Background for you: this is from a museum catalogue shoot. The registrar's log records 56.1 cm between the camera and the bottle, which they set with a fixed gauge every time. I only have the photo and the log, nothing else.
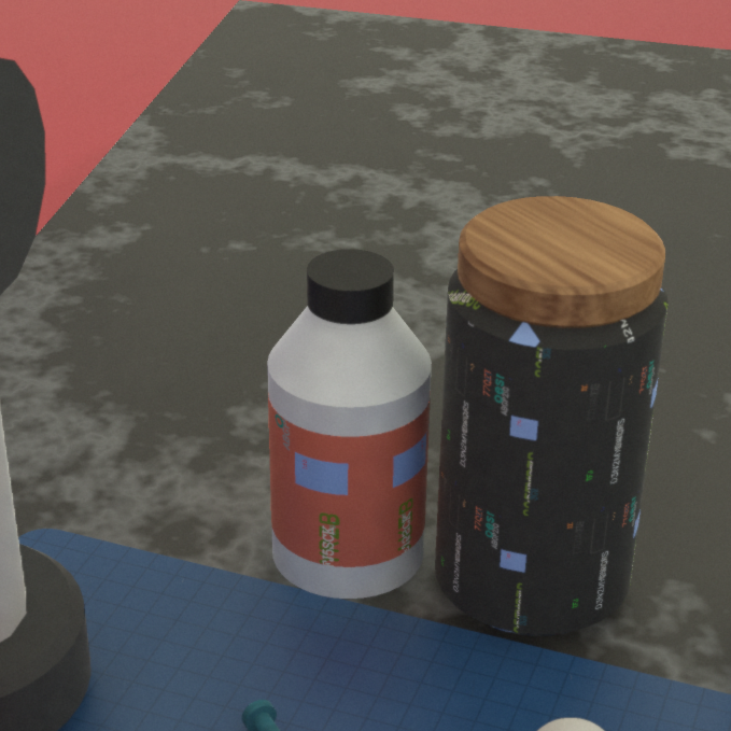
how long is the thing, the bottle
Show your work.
Depth = 56.1 cm, as given
Edges: (349, 249), (349, 598)
Span in the image = 598 - 249 = 349 px
Focal length ≈ 1670 px
Actual span = depth * span in the image / focal length = 56.1 * 349 / 1670 = 11.7 cm
